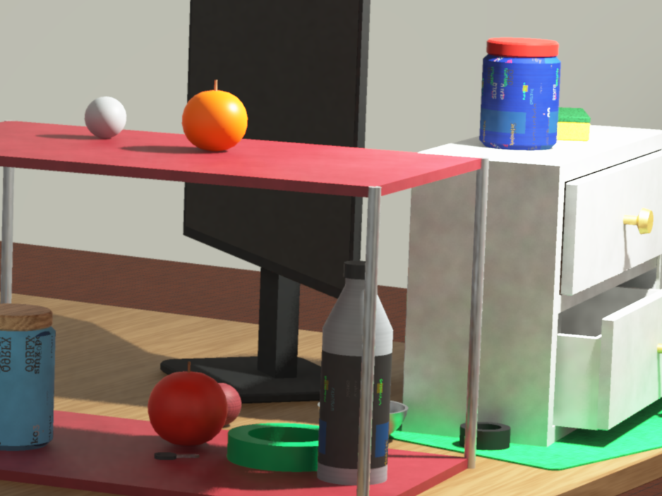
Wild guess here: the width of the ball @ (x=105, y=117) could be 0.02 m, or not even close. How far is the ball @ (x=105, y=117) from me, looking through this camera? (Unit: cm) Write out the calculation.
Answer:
True size: about 3.9 cm
Edges: (85, 117), (125, 117)
Size in the image = 125 - 85 = 40 px
Focal length: about 3260 px
Distance from the camera = focal length * true size / size in the image = 3260 * 3.9 / 40 = 317.9 cm
